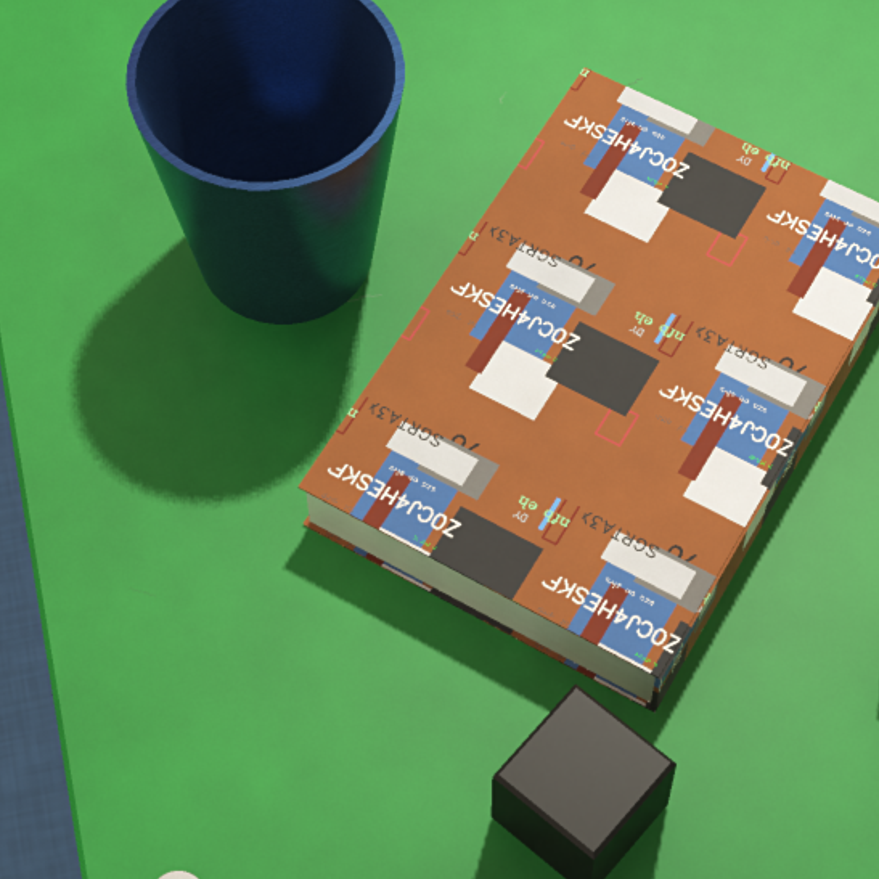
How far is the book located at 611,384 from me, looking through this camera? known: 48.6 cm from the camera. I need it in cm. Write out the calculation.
Depth = 48.6 cm (given)
There's nothing to calculate: the depth is 48.6 cm.
